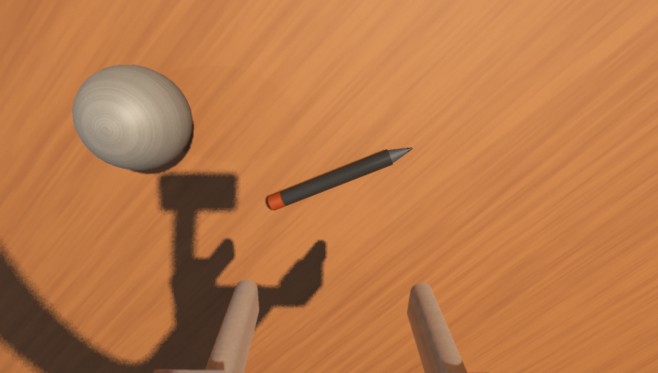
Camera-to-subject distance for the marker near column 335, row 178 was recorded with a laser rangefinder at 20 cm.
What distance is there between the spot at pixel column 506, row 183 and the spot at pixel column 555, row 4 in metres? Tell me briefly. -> 0.103 m
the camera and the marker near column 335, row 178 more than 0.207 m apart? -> no
